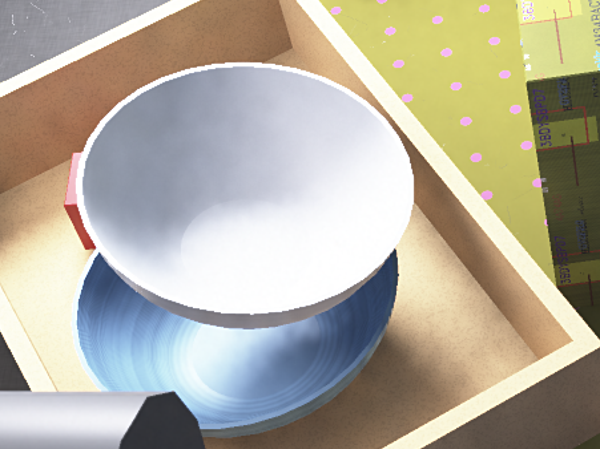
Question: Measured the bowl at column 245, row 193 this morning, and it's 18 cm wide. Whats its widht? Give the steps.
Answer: Real span = 18.0 cm (from the question)
There's nothing to calculate: the width is 18.0 cm.
